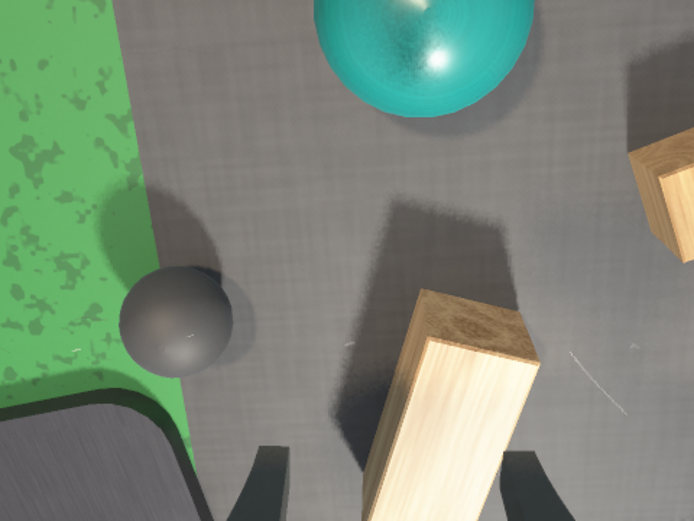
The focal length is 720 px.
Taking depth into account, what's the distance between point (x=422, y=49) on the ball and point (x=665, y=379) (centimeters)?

16.3

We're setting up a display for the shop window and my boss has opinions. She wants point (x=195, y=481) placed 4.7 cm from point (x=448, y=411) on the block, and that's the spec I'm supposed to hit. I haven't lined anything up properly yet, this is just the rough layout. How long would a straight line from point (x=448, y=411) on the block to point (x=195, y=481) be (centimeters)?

11.4

